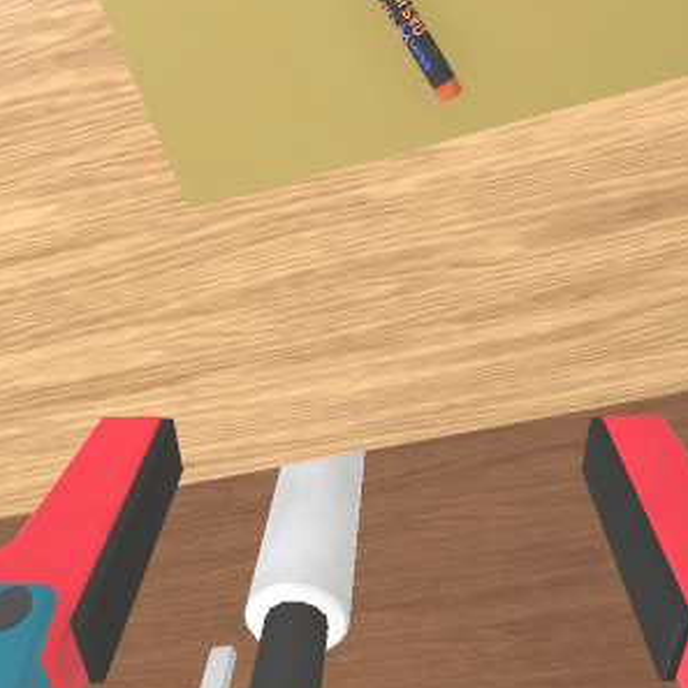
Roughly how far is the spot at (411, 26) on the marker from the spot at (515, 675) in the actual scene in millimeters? Somewhere around 1839 millimeters.
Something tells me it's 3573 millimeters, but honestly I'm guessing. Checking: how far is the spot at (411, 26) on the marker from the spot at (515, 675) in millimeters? 1839 millimeters or so.
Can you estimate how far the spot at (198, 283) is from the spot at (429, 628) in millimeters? My estimate is 1514 millimeters.
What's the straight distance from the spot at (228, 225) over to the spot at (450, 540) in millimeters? About 1289 millimeters apart.
